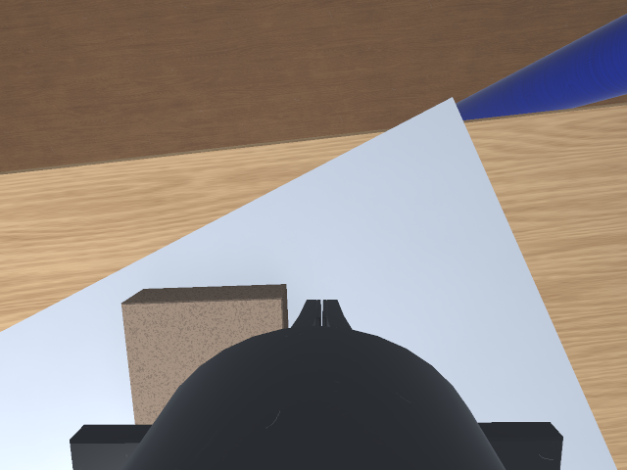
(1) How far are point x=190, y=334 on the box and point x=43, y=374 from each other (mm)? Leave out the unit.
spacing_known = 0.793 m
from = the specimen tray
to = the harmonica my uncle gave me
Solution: 132
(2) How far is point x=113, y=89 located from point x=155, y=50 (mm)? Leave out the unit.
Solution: 164
